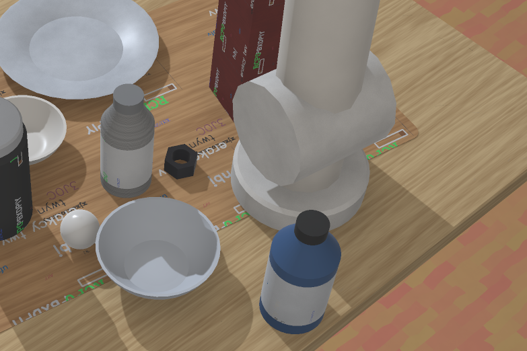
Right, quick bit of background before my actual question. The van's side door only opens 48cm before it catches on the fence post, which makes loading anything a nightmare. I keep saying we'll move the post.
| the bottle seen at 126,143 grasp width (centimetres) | 5 |
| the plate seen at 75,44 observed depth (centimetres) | 127 |
